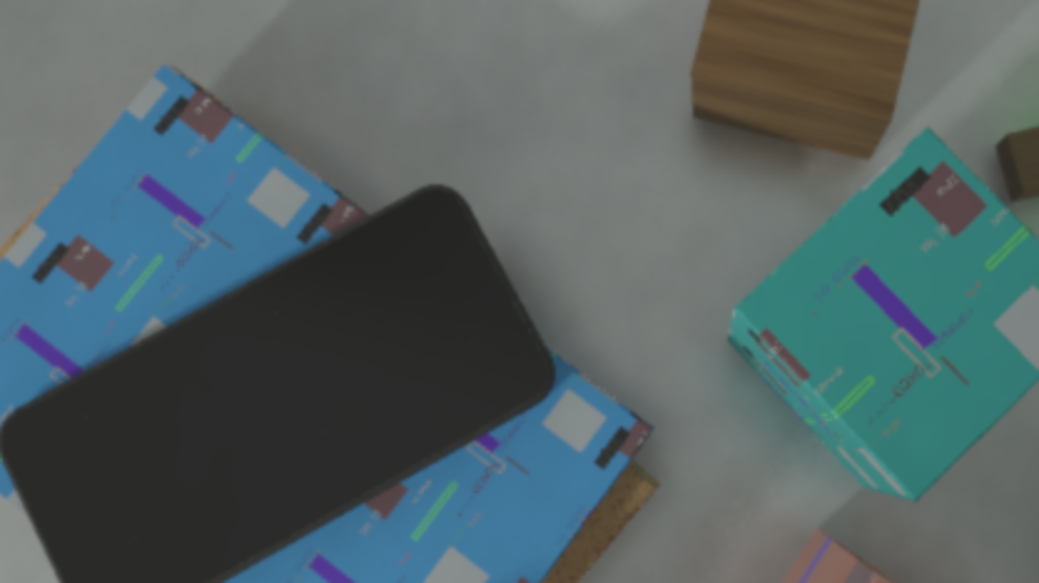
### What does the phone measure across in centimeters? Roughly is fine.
Roughly 7 centimetres.

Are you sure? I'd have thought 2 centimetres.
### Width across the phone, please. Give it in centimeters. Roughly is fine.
Roughly 7 centimetres.

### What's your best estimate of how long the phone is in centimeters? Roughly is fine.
Roughly 15 centimetres.

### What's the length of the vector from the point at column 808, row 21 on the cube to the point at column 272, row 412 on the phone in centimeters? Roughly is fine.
Roughly 20 centimetres.

